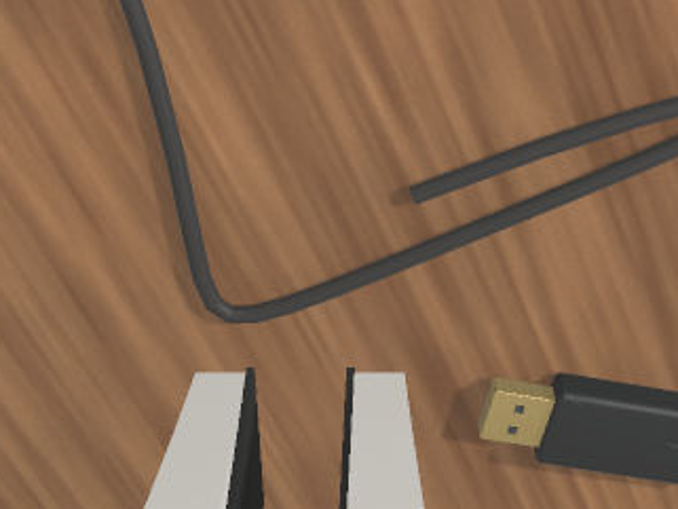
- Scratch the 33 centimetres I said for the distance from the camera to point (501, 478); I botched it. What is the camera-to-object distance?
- 29 centimetres.
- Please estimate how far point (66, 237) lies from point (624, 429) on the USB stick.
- 11 centimetres
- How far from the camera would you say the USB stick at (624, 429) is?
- Looks like 27 centimetres.
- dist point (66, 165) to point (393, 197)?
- roughly 6 centimetres
